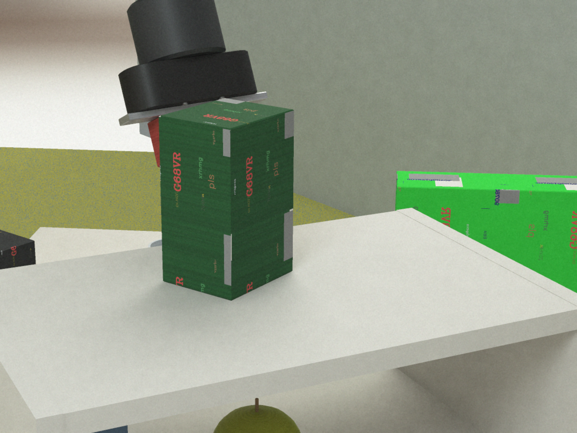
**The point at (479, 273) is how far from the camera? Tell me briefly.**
I'd estimate 35.5 inches.

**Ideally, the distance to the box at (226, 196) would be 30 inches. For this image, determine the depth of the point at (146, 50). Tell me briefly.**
It's 37.9 inches away.

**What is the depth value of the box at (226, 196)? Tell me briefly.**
Looks like 32.3 inches.

